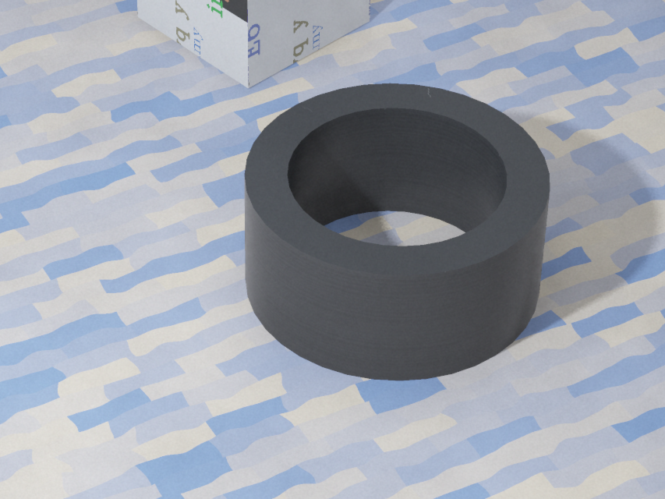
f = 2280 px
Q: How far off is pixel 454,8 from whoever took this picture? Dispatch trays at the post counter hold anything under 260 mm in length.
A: 950 mm
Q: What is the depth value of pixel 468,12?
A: 948 mm
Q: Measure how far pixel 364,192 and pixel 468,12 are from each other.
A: 139 mm
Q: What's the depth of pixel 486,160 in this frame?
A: 811 mm
